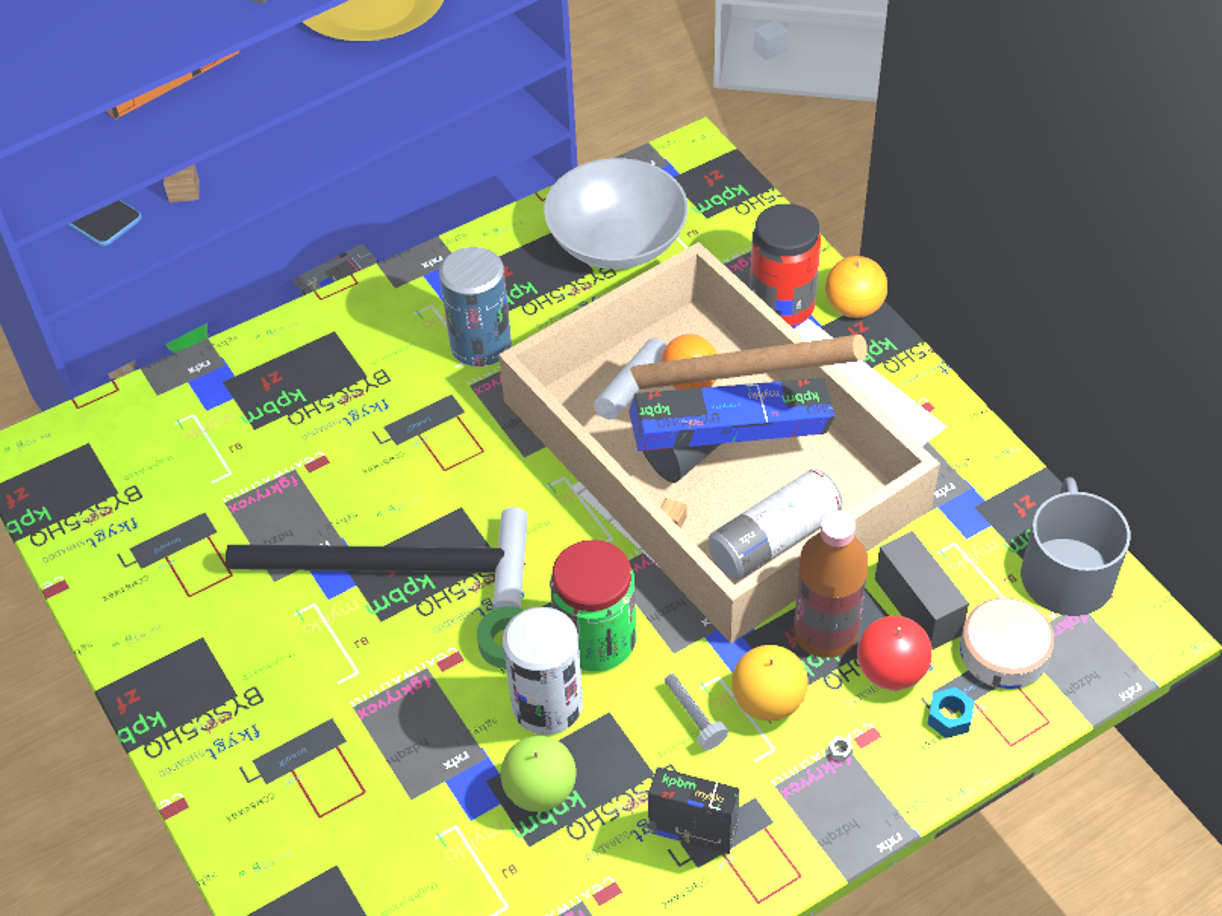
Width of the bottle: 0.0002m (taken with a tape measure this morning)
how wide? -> About 0.06m, going by the photo. Is 0.0002m a typo?
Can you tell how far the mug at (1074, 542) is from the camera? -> roughly 1.84m
